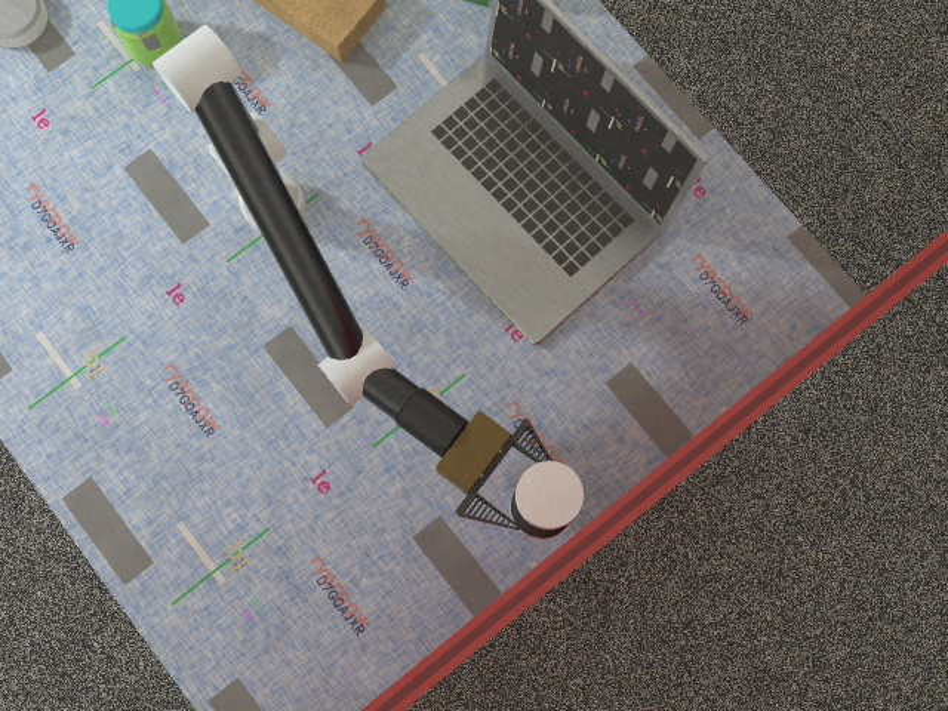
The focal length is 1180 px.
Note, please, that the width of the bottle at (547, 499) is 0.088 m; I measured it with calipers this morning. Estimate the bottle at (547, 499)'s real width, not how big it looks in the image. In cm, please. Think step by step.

Real size: about 8.8 cm (given)
There's nothing to calculate: the width is 8.8 cm.
